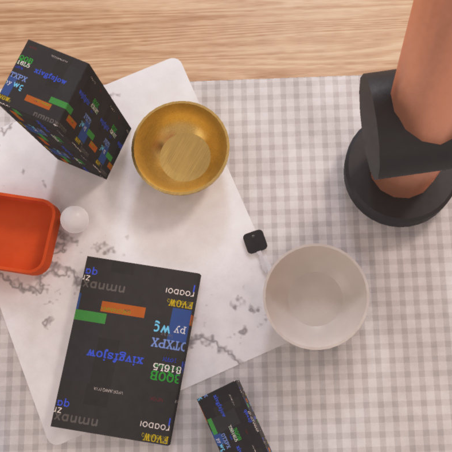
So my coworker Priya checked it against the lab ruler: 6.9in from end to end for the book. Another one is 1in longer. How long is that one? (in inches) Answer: 7.9
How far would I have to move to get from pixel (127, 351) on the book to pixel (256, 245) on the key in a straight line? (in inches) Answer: 6.8
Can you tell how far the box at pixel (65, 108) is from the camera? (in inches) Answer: 25
